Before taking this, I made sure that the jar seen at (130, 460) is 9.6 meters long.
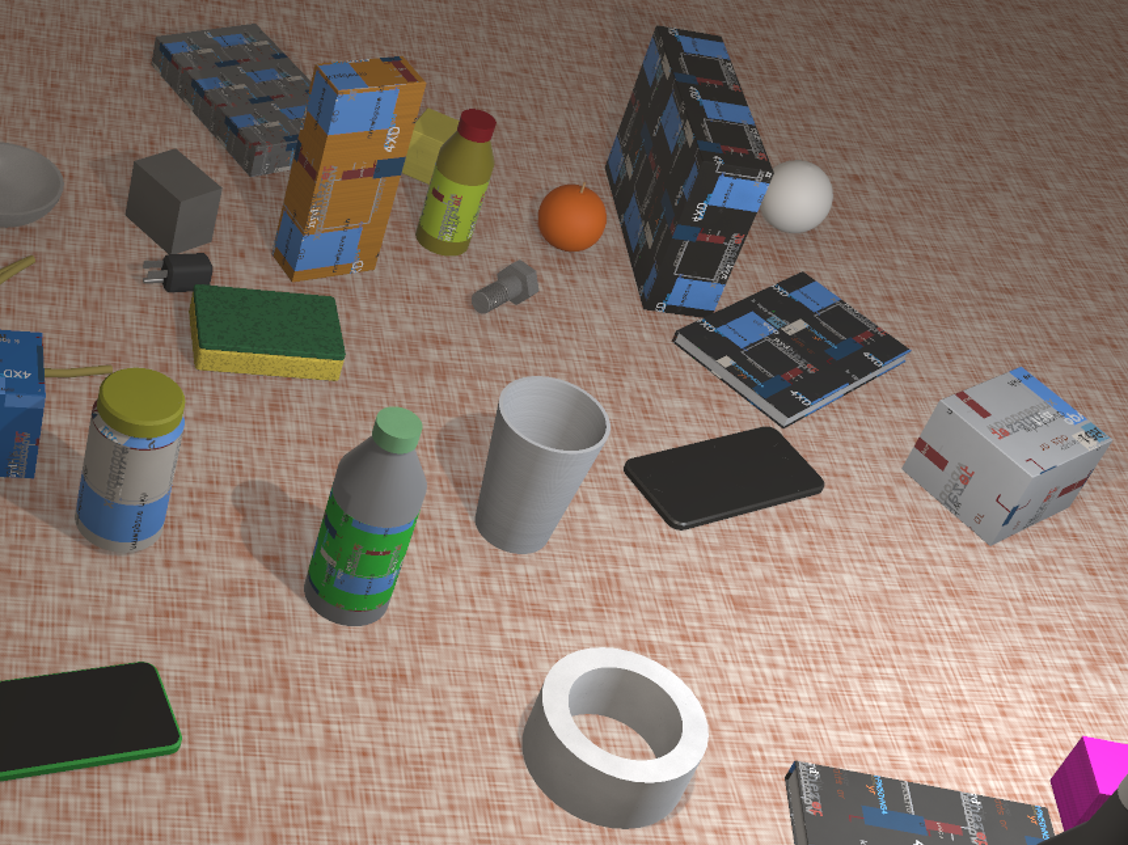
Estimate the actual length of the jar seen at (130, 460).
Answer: That 9.6 meters doesn't fit this picture. I'd estimate 0.13 meters.
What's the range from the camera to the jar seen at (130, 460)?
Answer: about 1.21 meters
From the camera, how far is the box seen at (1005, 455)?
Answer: about 1.45 meters
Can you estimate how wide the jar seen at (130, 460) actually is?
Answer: about 0.06 meters
